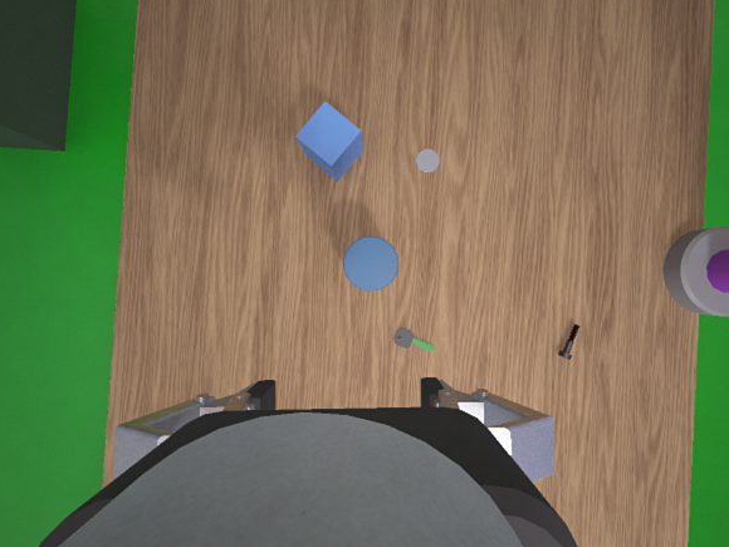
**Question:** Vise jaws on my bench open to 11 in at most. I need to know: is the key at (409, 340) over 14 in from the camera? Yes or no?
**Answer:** No.

